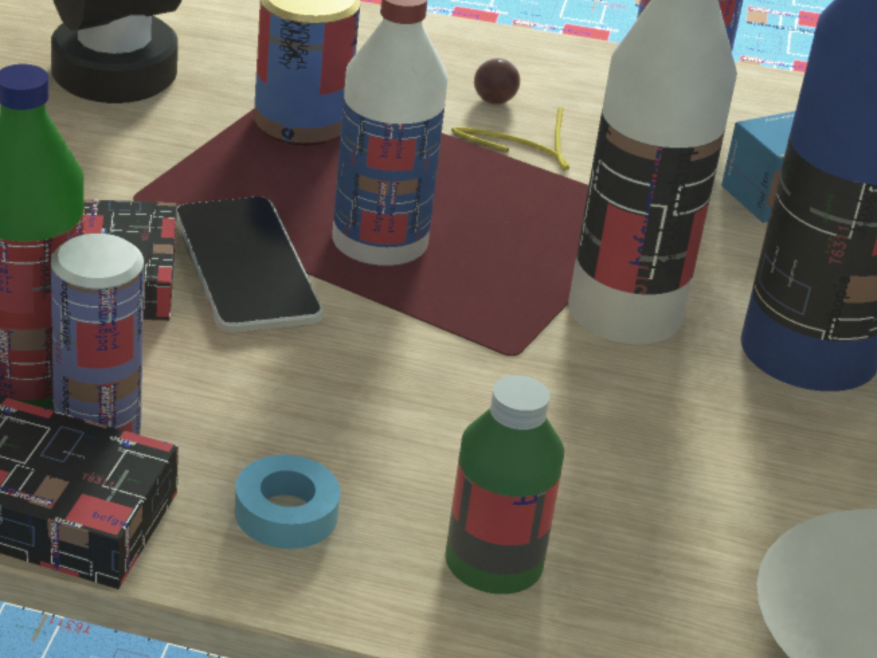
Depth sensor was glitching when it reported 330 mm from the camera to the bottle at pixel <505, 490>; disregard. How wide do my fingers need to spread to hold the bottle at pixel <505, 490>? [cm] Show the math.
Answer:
Distance ≈ 103.1 cm
Endpoints: (457, 476), (556, 492)
Apparent span = √((556 - 457)² + (492 - 476)²) = 100 px
Focal length ≈ 1910 px
Physical span = distance × apparent span / focal length = 103.1 × 100 / 1910 = 5.4 cm
